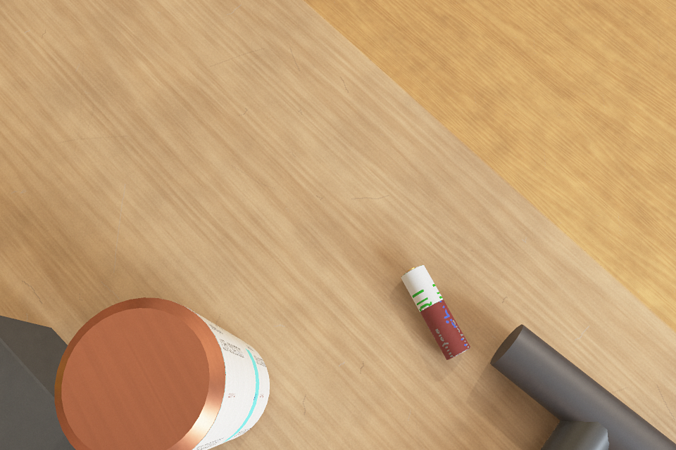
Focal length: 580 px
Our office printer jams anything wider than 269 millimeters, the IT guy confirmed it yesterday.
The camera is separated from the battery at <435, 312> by 303 millimeters.
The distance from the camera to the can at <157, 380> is 177 millimeters.
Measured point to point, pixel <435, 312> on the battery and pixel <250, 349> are 98 millimeters apart.
